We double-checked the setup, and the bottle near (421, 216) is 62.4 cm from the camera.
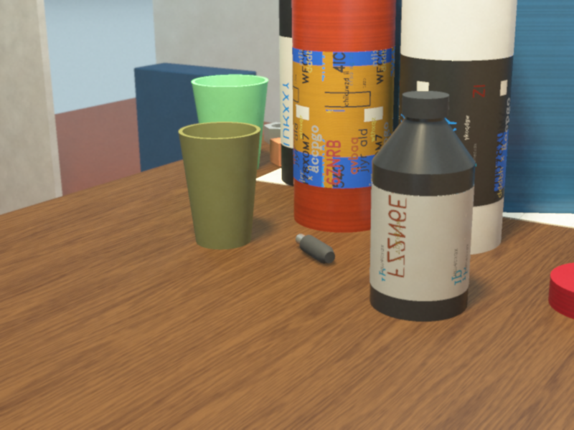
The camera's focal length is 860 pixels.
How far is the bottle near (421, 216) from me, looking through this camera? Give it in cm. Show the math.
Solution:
Depth = 62.4 cm (given)
No estimate is needed, so the answer is 62.4 cm.
